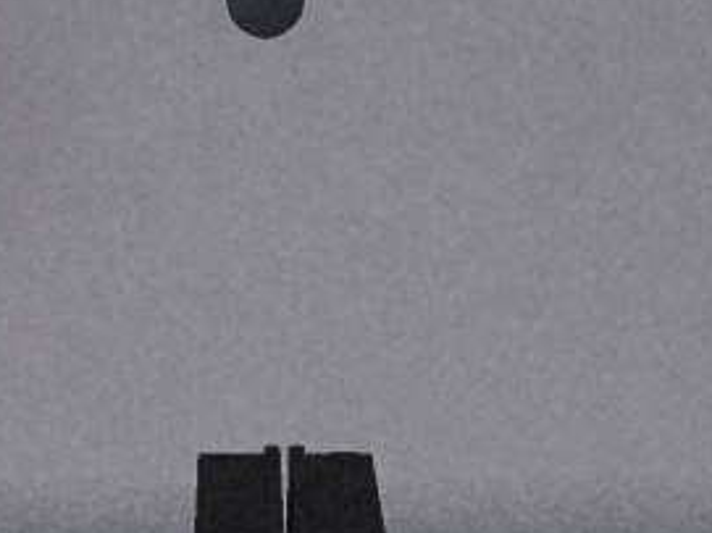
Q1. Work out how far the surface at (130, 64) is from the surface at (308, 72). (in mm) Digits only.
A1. 47

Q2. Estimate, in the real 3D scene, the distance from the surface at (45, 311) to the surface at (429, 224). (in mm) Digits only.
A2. 109

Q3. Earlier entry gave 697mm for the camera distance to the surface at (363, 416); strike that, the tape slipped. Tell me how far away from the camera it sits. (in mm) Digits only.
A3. 264

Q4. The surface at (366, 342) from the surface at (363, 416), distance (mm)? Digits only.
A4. 22

